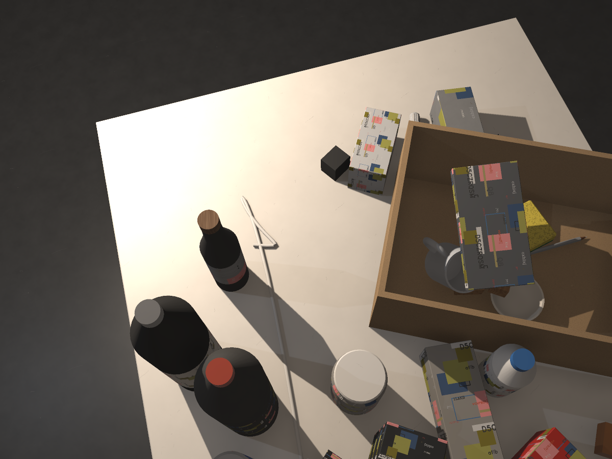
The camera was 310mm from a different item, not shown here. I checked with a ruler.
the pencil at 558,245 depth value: 1014mm
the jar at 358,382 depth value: 818mm
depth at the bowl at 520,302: 978mm
